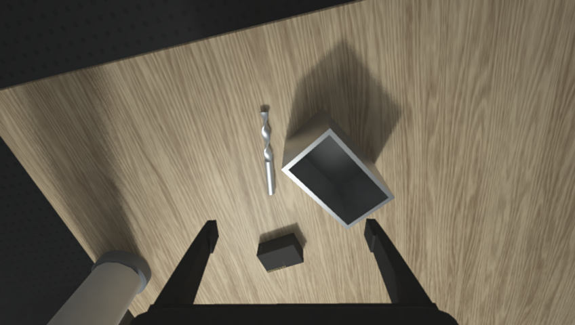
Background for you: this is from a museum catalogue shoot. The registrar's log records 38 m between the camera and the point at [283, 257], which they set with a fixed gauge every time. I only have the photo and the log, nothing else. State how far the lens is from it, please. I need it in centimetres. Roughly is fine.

About 38 cm, going by the photo. Is 38 m a typo?

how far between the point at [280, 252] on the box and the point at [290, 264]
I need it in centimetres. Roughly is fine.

3 cm

